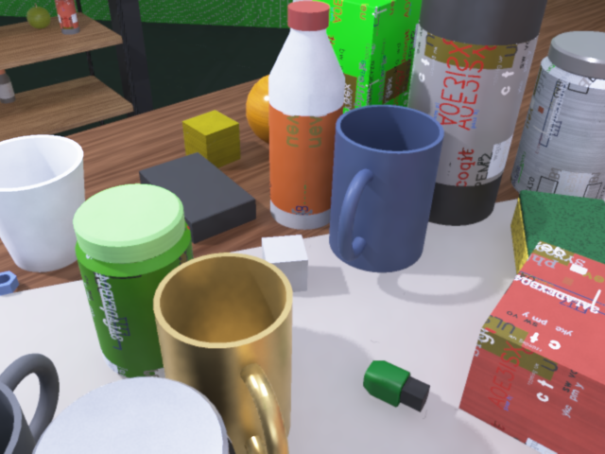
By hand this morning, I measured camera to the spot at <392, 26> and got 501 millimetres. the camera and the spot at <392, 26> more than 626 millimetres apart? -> nope
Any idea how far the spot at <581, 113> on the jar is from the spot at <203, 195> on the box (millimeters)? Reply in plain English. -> The Euclidean distance from the spot at <581, 113> on the jar to the spot at <203, 195> on the box measures 311 millimetres.
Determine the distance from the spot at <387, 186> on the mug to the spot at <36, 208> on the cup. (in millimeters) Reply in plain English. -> The segment joining the spot at <387, 186> on the mug and the spot at <36, 208> on the cup has a length of 244 millimetres.
